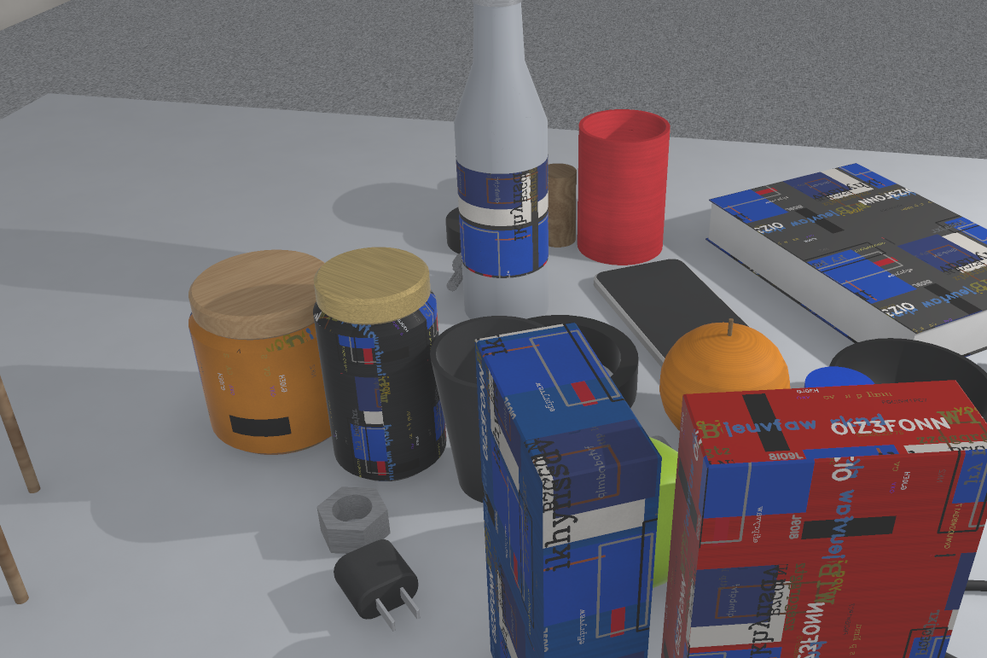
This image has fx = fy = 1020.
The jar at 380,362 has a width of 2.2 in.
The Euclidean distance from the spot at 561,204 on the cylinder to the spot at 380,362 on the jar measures 11.8 in.
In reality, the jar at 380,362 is 2.2 in wide.
